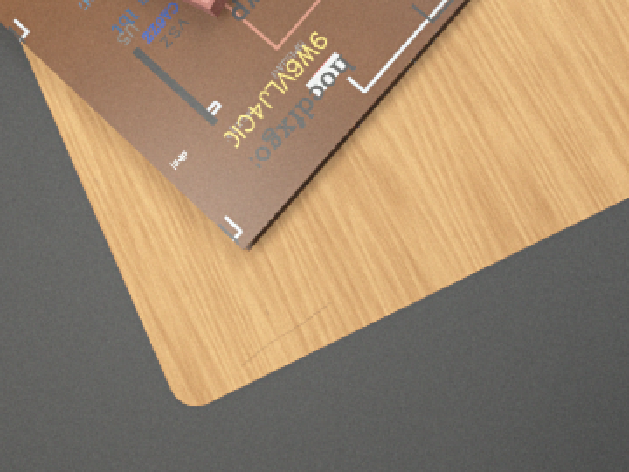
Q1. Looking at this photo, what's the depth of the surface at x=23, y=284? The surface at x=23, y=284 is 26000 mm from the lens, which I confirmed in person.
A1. I think there's been a mix-up: it looks like 378 mm, not 26000 mm.

